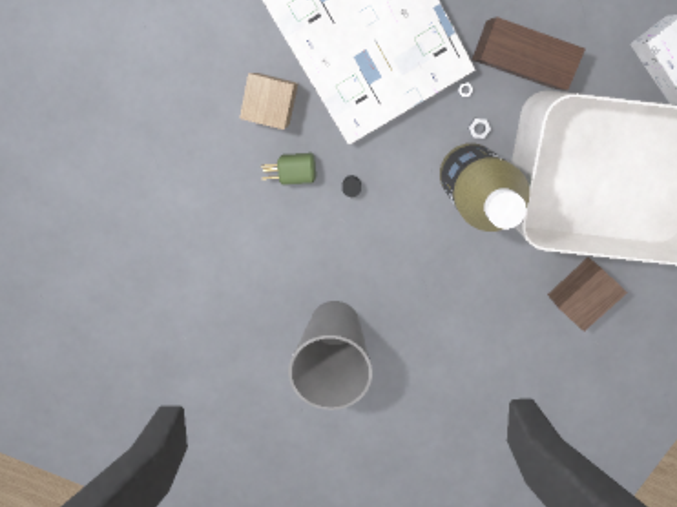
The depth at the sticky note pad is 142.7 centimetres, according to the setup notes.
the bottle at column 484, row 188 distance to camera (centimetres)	45.8
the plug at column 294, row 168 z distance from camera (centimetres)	56
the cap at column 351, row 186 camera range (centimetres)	57.8
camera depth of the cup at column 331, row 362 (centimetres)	62.6
